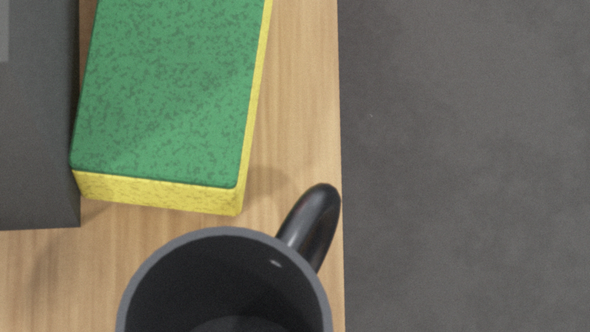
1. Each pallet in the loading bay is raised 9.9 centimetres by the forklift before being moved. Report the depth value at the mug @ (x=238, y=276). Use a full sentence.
Along the camera's viewing axis, the mug @ (x=238, y=276) is 63.1 centimetres out.
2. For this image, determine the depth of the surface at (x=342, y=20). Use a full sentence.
The distance from the camera to the surface at (x=342, y=20) is 158.2 centimetres.
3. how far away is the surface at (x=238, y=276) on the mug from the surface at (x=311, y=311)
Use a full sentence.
The 3D distance between the surface at (x=238, y=276) on the mug and the surface at (x=311, y=311) comes to 3.2 centimetres.
